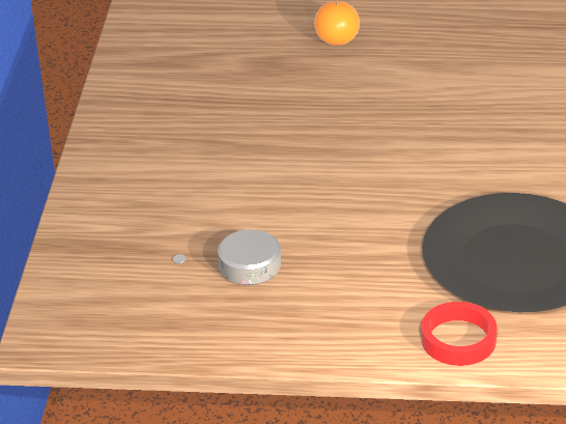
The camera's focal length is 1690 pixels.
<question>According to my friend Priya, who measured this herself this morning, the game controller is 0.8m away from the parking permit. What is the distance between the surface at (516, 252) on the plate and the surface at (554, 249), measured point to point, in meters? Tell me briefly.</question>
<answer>Between the surface at (516, 252) on the plate and the surface at (554, 249), the distance is 0.05m.</answer>
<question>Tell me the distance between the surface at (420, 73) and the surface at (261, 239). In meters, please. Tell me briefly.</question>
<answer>Measured point to point, the surface at (420, 73) and the surface at (261, 239) are 0.52m apart.</answer>
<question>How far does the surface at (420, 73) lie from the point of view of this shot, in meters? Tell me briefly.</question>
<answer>The z-distance from the camera to the surface at (420, 73) is 2.68m.</answer>
